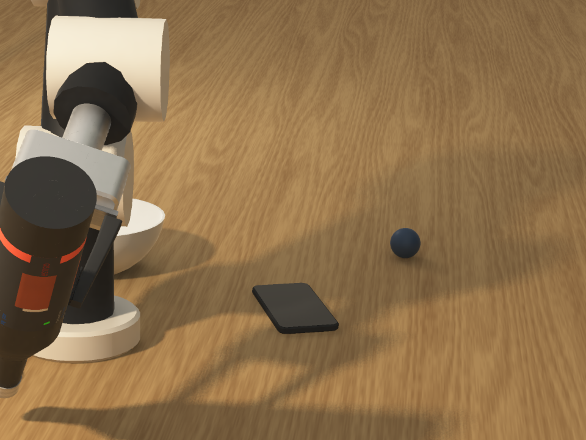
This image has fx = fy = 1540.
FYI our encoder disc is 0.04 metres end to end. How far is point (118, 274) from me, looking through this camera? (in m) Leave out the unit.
1.93
